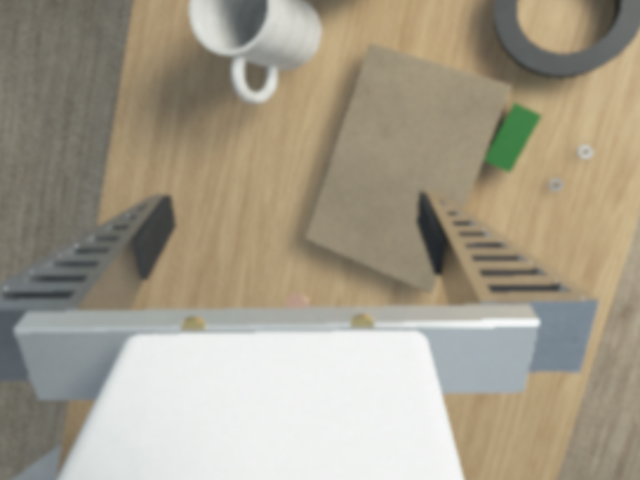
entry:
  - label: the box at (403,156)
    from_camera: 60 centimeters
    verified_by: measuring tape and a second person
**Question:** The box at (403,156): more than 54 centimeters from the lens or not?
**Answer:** yes

